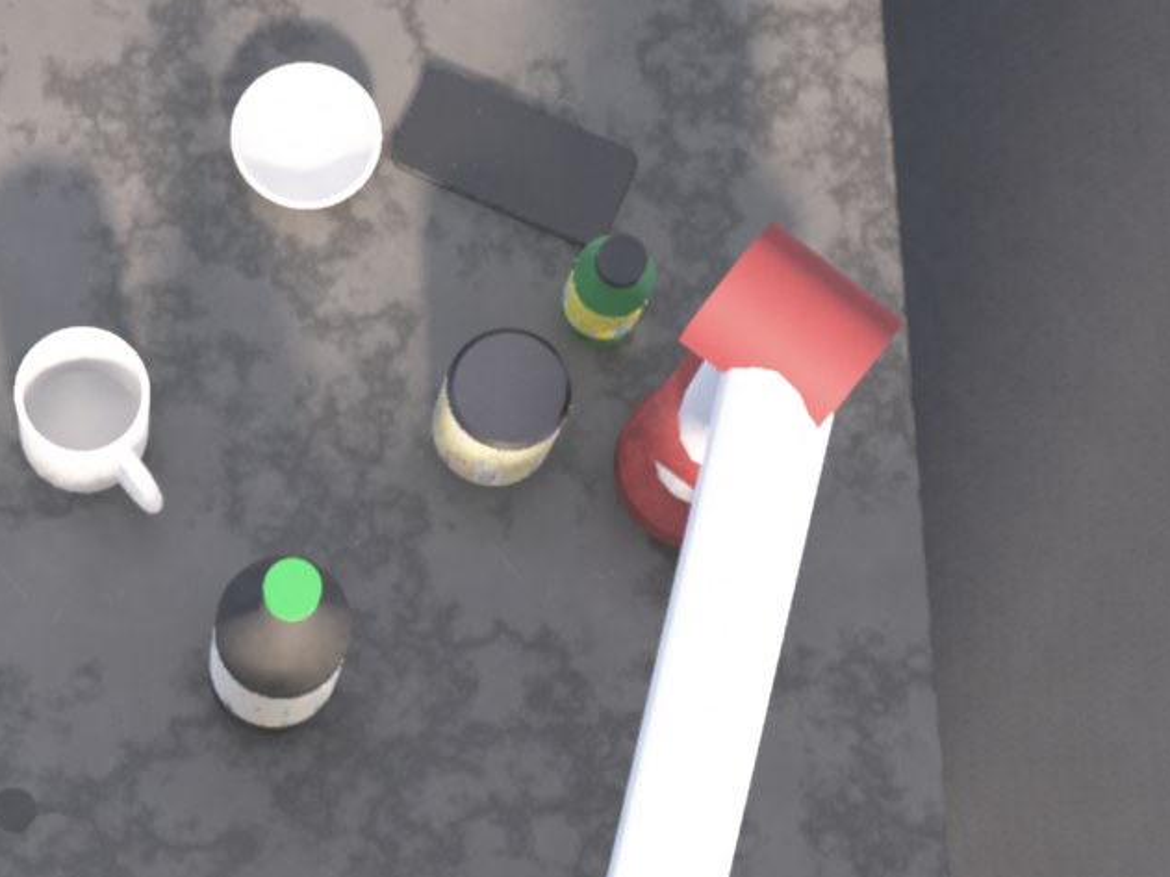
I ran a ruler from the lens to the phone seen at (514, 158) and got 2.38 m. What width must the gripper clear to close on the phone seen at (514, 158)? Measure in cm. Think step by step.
Depth ~ 238.0 cm (given)
Endpoints: (493, 208), (535, 111)
Size in the image = sqrt((535 - 493)**2 + (208 - 111)**2) = 106 px
Focal length ~ 3850 px
True size = depth * size in the image / focal length = 238.0 * 106 / 3850 = 6.6 cm
